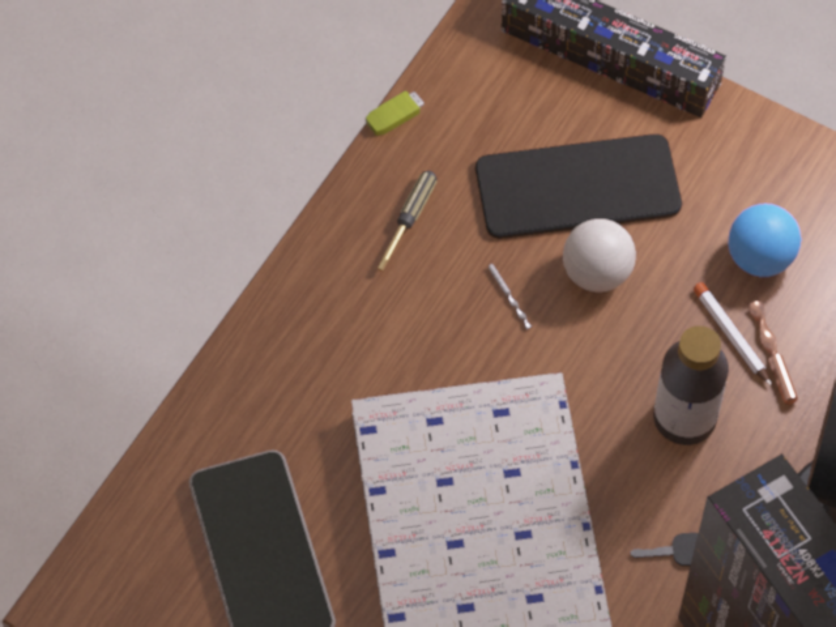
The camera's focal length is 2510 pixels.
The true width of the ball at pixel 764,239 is 6cm.
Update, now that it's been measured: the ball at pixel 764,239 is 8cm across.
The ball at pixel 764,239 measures 8cm across.
